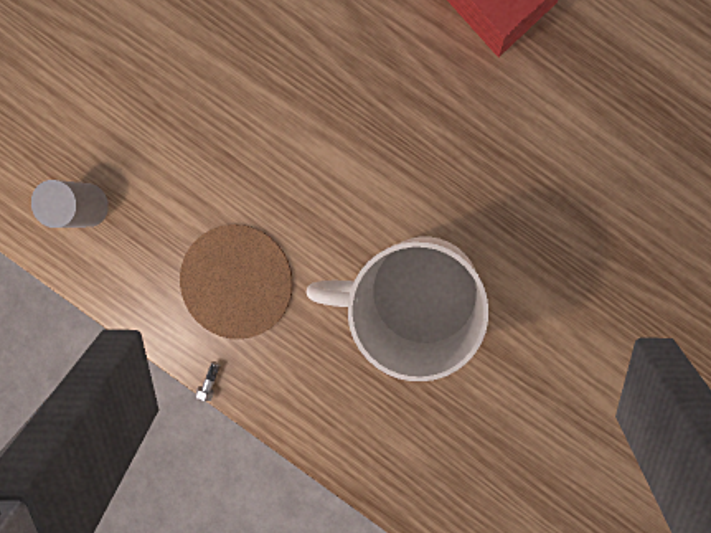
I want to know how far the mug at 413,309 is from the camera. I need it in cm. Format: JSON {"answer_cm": 45.1}
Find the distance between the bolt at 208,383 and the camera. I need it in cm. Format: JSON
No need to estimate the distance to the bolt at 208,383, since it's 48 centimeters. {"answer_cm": 48}
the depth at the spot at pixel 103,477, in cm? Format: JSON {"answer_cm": 10.7}
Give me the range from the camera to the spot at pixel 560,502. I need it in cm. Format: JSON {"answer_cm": 45}
